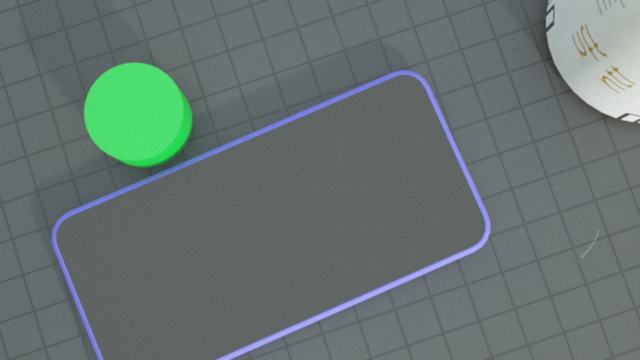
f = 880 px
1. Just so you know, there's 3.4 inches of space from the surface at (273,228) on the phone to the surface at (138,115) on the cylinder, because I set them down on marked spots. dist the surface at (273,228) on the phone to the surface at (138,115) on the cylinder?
From what you told me, 3.4 inches.
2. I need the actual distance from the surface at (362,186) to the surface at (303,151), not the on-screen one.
I get 1.4 inches.
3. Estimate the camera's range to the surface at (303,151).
Depth: 17.4 inches.
